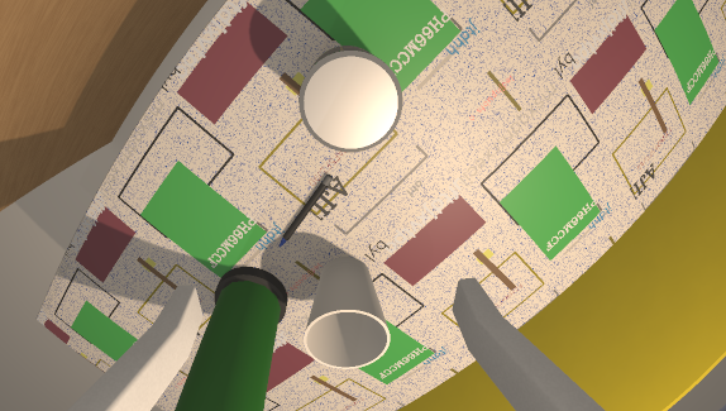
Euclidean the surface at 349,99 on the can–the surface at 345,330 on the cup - 266 mm
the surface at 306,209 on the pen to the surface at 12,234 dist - 1515 mm
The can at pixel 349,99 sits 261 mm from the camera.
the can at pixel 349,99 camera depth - 261 mm
